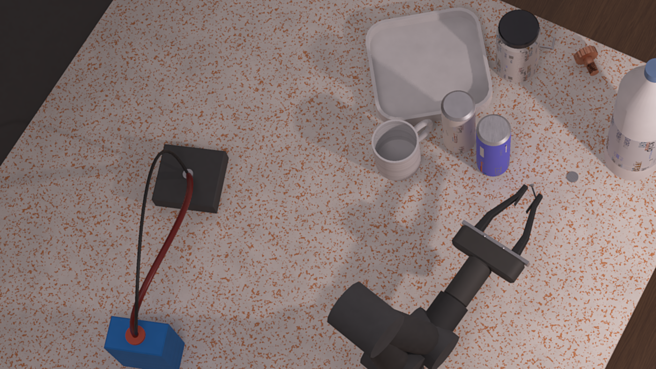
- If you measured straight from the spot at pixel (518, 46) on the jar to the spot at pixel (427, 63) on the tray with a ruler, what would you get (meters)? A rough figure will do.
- ~0.2 metres
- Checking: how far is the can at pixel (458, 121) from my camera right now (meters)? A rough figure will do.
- ~2 metres
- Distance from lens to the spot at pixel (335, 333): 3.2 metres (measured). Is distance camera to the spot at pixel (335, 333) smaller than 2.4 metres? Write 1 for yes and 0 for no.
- 0
